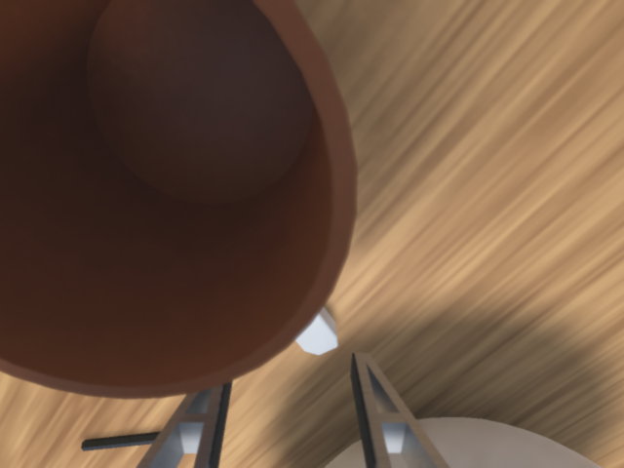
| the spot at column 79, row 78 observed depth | 11 centimeters. |
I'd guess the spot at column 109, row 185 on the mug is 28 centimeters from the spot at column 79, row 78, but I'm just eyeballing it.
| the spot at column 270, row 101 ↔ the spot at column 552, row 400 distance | 18 centimeters. |
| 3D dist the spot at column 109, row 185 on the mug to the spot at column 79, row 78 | 3 centimeters. |
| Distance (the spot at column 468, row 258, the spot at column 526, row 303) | 3 centimeters. |
